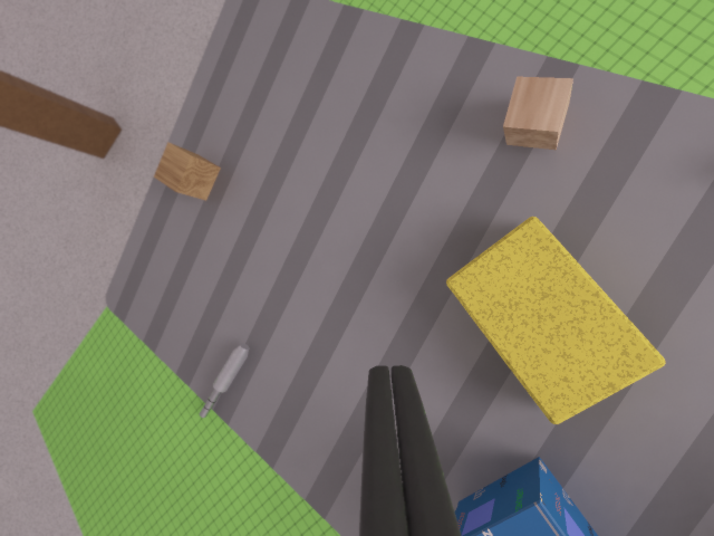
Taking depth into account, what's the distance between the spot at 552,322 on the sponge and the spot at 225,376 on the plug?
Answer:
22.9 cm.
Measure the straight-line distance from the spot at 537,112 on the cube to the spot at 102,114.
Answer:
162.5 cm.
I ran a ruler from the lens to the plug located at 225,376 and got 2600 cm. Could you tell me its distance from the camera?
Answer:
It looks closer to 29.2 cm, so I'd double-check that 2600 cm.
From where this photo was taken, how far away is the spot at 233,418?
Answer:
30.1 cm.
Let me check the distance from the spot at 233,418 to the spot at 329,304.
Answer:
12.4 cm.
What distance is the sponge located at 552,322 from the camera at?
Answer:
18.6 cm.
